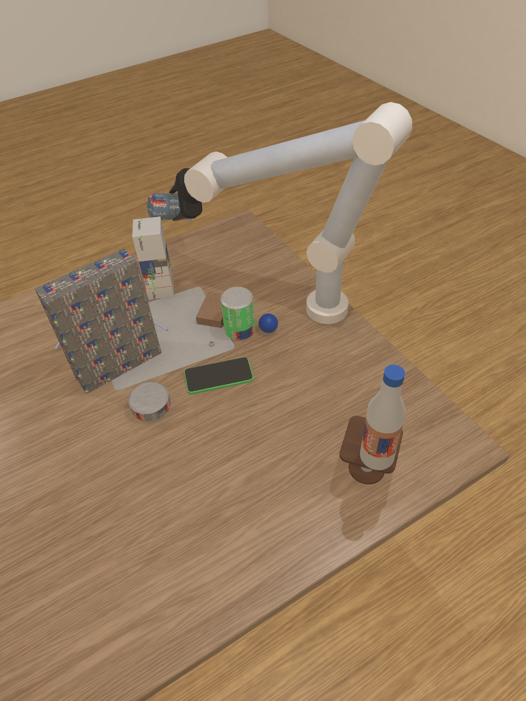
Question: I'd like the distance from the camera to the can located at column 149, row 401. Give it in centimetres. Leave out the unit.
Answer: 116

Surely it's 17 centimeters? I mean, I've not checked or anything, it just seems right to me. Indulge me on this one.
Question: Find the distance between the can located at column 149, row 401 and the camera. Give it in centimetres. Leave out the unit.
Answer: 116

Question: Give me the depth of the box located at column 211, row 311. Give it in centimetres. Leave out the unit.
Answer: 135

